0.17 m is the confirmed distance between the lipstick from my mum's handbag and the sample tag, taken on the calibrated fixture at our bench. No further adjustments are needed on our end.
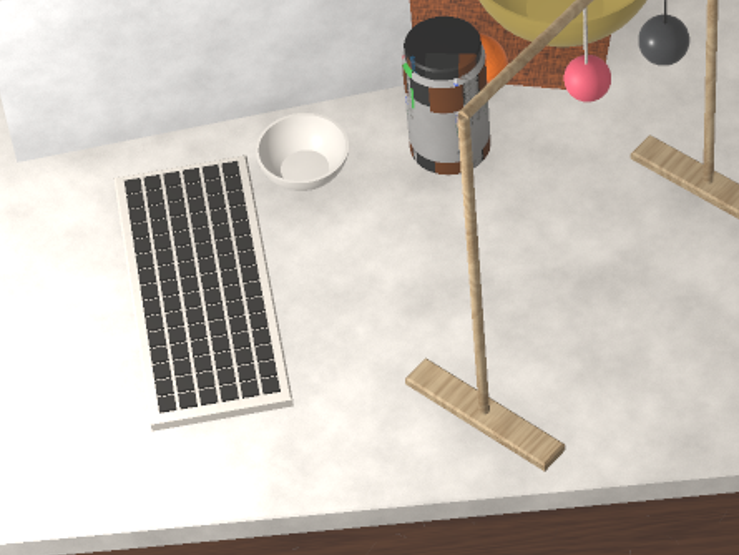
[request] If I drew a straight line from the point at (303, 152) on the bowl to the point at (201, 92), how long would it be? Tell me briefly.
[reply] Approximately 0.11 m.
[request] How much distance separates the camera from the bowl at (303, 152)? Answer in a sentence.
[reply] It's about 2.87 m away.
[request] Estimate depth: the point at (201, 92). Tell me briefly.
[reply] Roughly 2.87 m.
